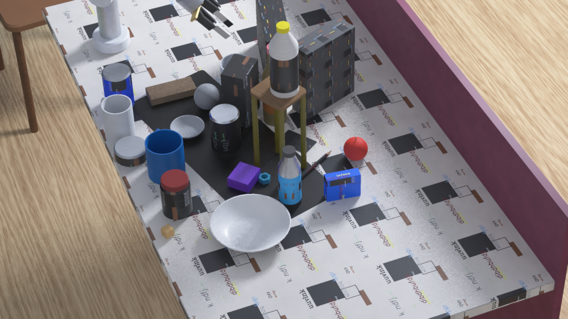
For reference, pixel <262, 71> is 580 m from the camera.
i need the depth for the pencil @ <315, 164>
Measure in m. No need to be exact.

Maybe 3.5 m.

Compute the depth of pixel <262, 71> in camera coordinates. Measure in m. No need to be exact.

That 580 m doesn't fit this picture. I'd estimate 3.7 m.

